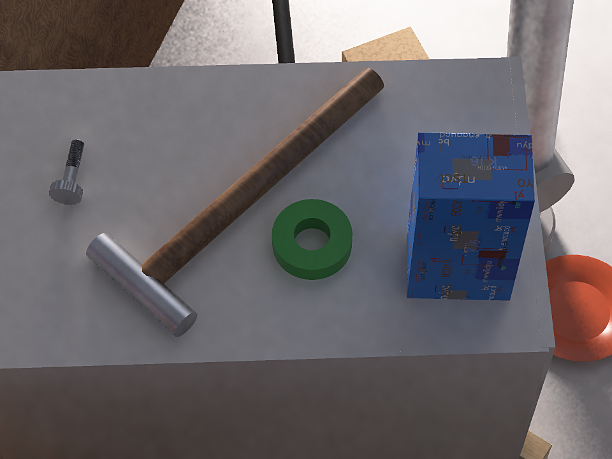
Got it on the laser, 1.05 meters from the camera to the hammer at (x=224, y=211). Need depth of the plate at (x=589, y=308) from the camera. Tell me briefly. Measured from the camera, the plate at (x=589, y=308) is 1.53 meters away.
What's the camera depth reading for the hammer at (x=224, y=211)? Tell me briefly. Along the camera's viewing axis, the hammer at (x=224, y=211) is 1.05 meters out.
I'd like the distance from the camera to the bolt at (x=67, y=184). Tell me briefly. In camera coordinates, the bolt at (x=67, y=184) has a depth of 1.06 meters.
